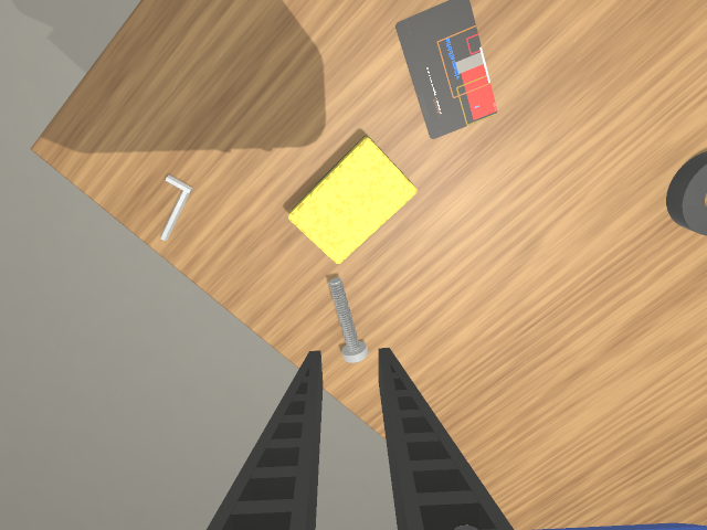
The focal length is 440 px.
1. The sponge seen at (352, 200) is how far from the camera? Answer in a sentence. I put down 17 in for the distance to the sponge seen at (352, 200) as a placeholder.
Measured from the camera, the sponge seen at (352, 200) is 13.3 in away.
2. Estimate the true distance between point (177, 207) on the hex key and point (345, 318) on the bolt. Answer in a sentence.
The segment joining point (177, 207) on the hex key and point (345, 318) on the bolt has a length of 6.5 in.
